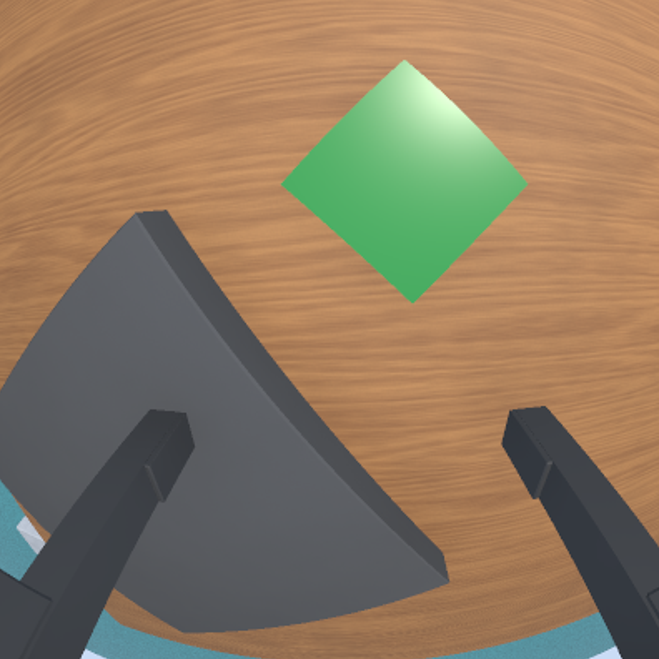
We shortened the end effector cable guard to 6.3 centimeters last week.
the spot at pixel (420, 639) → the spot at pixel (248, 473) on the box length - 25.2 centimeters.
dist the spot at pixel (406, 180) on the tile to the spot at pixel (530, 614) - 34.4 centimeters.
